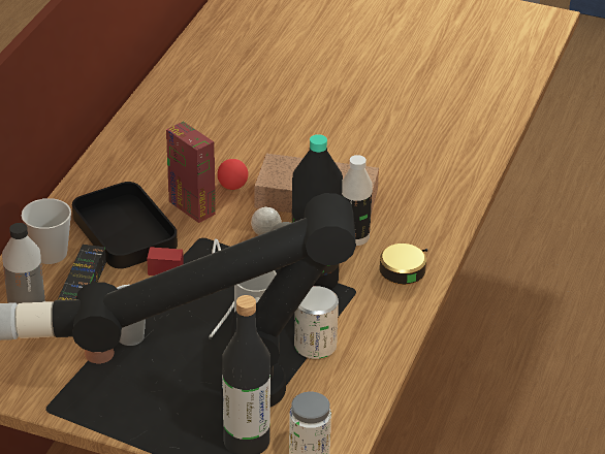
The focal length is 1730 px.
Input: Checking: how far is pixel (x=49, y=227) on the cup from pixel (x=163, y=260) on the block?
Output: roughly 0.21 m
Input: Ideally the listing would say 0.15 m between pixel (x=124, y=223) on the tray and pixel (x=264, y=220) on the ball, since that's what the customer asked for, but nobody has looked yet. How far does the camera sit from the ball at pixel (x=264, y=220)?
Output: roughly 3.23 m
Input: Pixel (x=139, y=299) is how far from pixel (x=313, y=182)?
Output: roughly 0.41 m
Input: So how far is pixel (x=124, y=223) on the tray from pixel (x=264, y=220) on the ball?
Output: roughly 0.27 m
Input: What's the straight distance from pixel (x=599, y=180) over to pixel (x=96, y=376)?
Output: roughly 2.04 m
